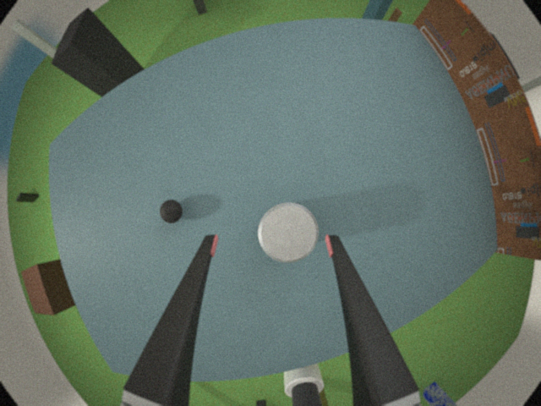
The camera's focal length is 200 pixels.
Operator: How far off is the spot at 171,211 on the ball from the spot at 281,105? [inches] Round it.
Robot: 11
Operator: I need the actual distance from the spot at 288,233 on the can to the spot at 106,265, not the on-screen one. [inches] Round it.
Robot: 17
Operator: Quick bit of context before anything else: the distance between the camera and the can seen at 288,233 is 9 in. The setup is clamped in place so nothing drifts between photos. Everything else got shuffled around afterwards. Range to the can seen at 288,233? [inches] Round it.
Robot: 9
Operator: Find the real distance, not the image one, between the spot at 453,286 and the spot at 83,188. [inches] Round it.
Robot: 38
